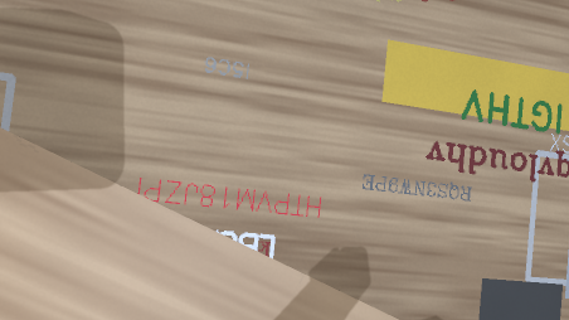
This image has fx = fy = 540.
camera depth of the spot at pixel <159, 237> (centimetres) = 14
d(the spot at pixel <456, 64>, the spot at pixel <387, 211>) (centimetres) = 5
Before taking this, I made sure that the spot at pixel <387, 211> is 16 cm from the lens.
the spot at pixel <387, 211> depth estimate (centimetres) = 16
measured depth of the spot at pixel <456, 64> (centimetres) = 17
